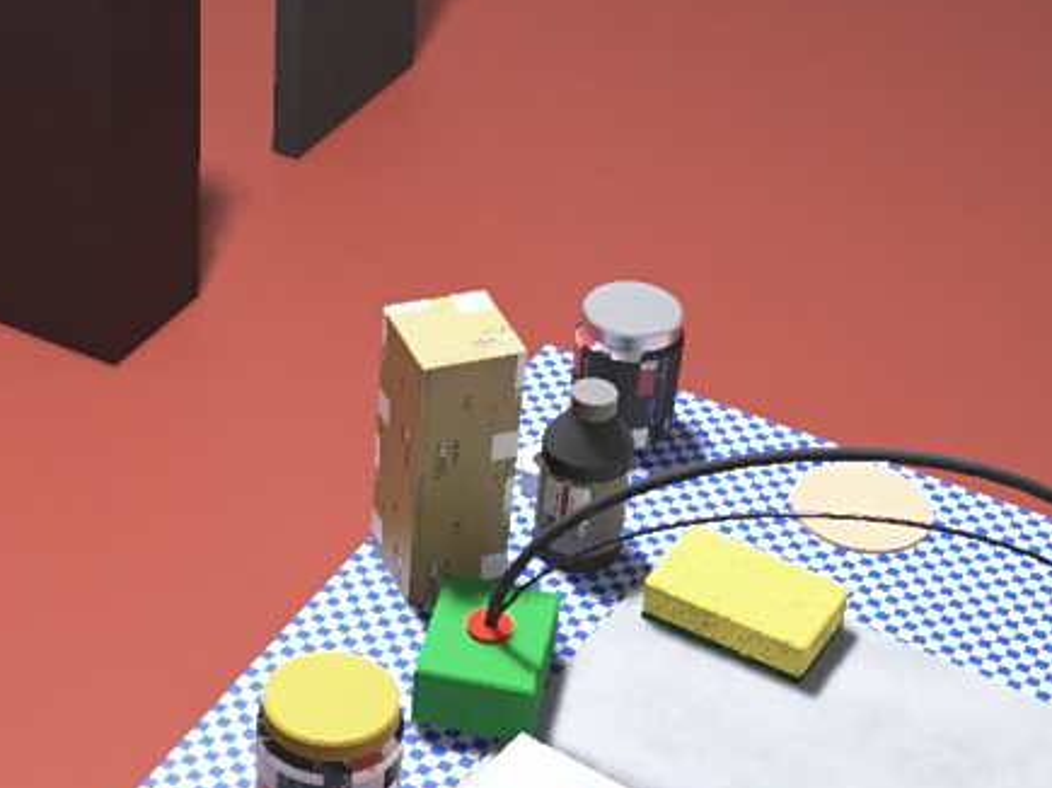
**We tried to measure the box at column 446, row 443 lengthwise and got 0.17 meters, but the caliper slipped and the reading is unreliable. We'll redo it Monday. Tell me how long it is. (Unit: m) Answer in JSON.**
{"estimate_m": 0.19}

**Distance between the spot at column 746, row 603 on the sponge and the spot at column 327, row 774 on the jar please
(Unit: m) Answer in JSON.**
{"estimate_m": 0.36}

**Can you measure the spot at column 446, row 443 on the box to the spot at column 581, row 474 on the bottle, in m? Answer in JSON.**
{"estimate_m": 0.11}

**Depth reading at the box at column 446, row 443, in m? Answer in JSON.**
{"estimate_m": 1.48}

